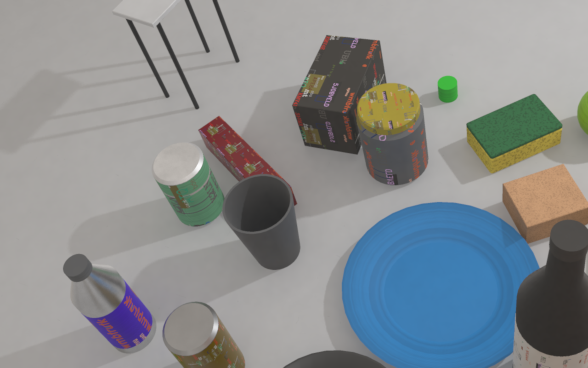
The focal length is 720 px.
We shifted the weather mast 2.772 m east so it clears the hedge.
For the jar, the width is 0.085 m.
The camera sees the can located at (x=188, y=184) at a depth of 0.968 m.
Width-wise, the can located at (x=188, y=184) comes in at 0.071 m.
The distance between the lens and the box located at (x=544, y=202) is 0.902 m.
